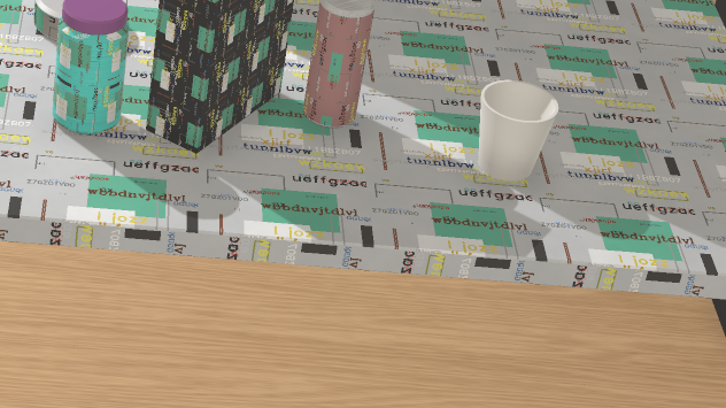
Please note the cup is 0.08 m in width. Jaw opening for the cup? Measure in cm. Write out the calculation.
Actual size ≈ 8.0 cm (as stated)
Answer: 8.0 cm
